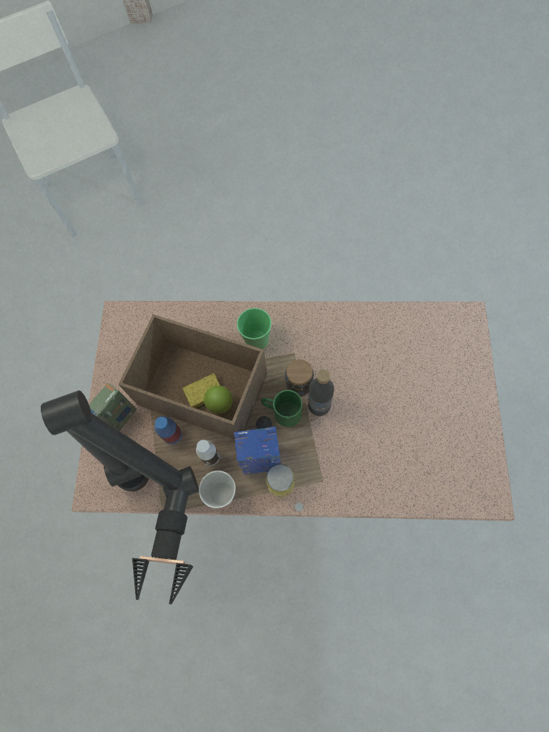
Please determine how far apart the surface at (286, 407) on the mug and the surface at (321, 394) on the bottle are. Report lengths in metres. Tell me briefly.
Roughly 0.18 m.
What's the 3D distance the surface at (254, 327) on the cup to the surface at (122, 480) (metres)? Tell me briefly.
It comes to 0.54 m.
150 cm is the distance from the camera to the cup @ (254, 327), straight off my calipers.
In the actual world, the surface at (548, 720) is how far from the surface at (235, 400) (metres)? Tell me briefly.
It comes to 1.72 m.
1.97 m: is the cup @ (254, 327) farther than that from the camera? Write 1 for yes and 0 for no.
0
